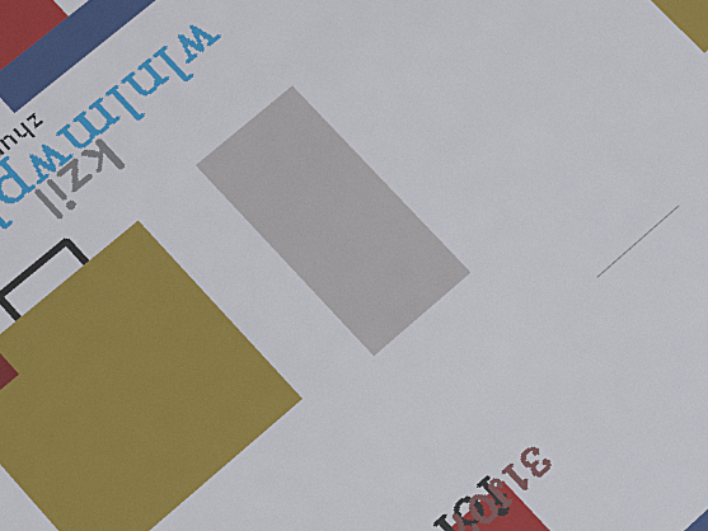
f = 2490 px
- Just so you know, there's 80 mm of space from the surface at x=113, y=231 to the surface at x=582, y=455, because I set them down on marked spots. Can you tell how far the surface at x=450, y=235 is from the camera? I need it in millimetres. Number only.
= 385
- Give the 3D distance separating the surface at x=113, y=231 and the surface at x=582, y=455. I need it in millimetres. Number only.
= 80
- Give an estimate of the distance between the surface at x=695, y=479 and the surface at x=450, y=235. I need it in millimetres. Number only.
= 53
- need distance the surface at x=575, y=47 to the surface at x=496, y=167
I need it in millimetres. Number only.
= 24
